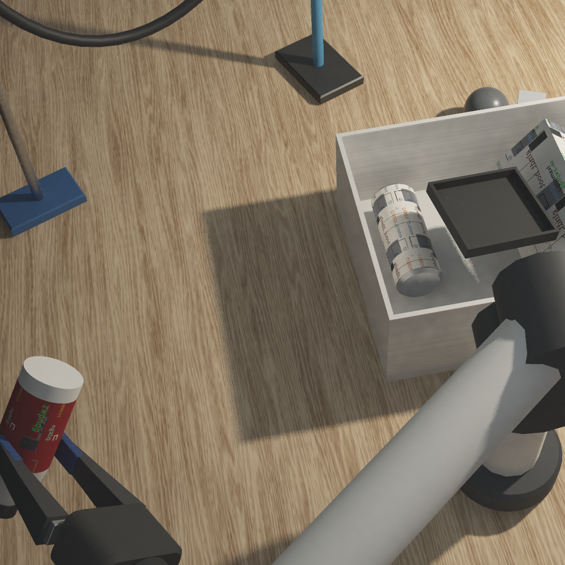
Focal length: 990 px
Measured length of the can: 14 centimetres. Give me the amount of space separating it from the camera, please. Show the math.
Actual size = 14.0 cm (given)
Edges: (387, 185), (424, 295)
Apparent size = √((424 − 387)² + (295 − 185)²) = 116 px
Distance = focal length × actual size / apparent size = 990 × 14.0 / 116 = 119.5 cm
